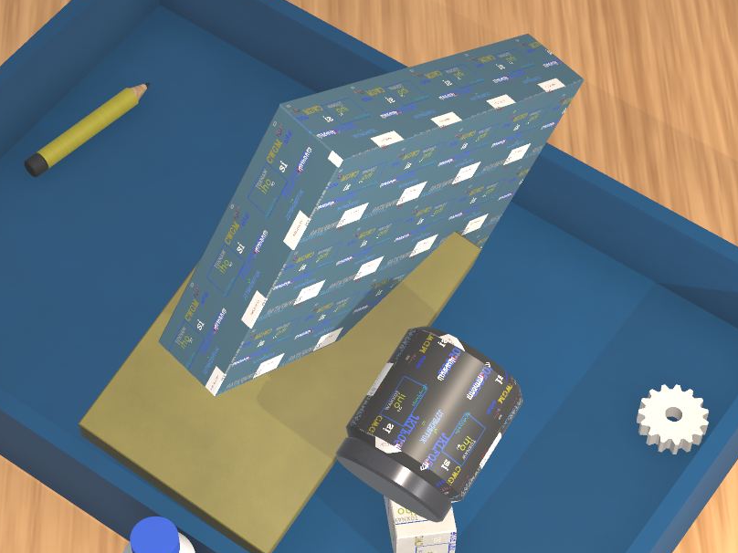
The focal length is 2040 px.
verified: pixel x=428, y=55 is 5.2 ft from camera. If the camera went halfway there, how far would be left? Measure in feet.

2.6 ft.

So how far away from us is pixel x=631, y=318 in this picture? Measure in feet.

4.7 ft.

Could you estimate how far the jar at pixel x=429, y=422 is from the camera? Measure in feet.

4.1 ft.

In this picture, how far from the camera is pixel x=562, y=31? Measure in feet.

5.2 ft.

